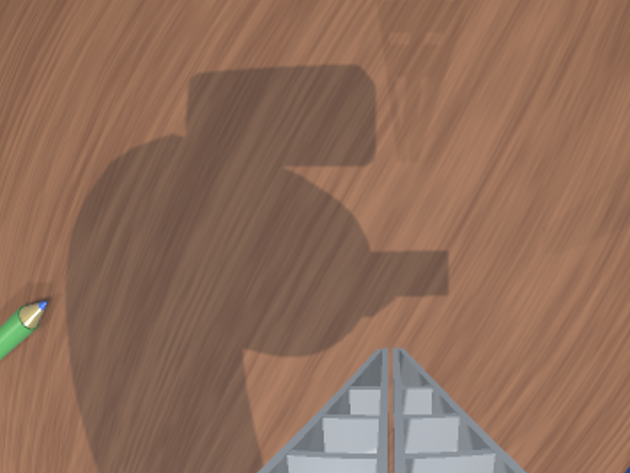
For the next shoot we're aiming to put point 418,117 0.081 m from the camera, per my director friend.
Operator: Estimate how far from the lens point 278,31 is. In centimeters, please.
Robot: Approx. 18.2 cm.
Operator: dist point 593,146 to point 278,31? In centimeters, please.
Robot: Approx. 15.6 cm.
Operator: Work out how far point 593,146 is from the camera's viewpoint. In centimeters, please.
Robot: Approx. 16.2 cm.
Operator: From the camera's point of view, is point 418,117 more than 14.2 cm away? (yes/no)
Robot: Yes.
